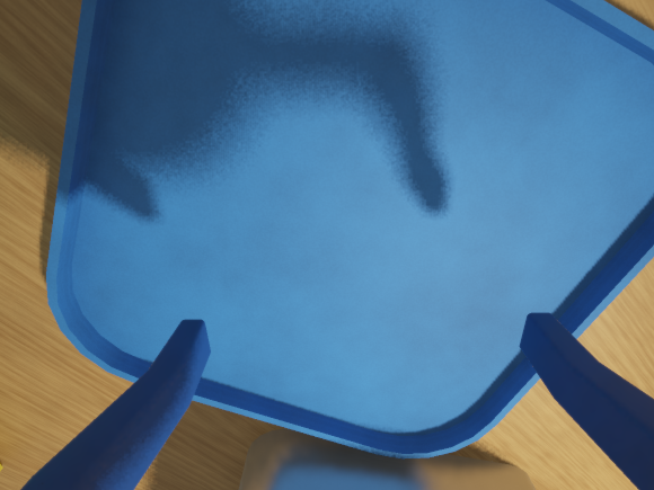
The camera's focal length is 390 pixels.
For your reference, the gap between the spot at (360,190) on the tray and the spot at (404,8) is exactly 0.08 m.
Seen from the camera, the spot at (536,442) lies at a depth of 0.29 m.
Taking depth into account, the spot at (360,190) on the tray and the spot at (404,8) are 0.08 m apart.
